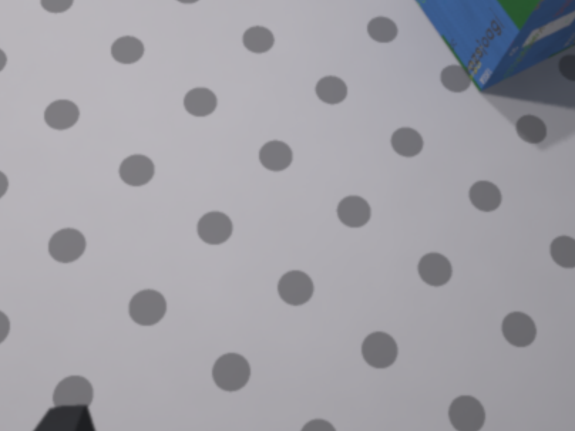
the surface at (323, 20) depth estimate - 31 cm
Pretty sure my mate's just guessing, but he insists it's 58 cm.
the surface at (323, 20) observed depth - 31 cm
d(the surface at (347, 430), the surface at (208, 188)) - 12 cm
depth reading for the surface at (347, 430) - 25 cm
